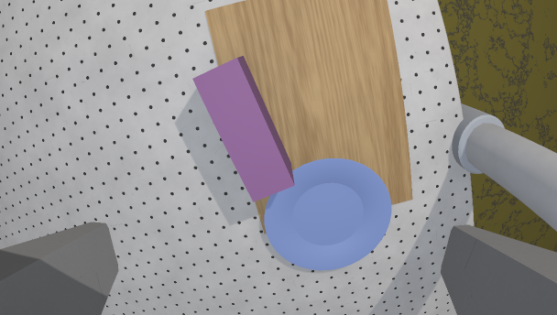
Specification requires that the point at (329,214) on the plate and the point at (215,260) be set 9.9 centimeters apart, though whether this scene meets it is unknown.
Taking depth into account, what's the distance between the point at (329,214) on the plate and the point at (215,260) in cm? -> 18.7
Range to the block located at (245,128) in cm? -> 34.1
